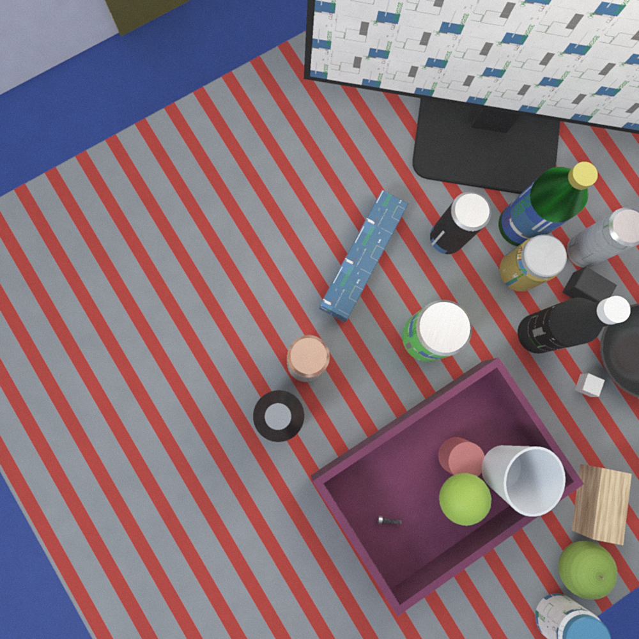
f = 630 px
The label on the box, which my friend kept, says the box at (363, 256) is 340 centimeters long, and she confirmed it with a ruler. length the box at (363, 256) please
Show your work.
340 centimeters can't be right, so I'll go by the picture.
Depth ≈ 90.7 cm
Endpoints: (332, 315), (395, 197)
Span in pixels = √((395 - 332)² + (315 - 197)²) = 134 px
True span = depth · span in pixels / focal length = 90.7 · 134 / 630 = 19.3 cm
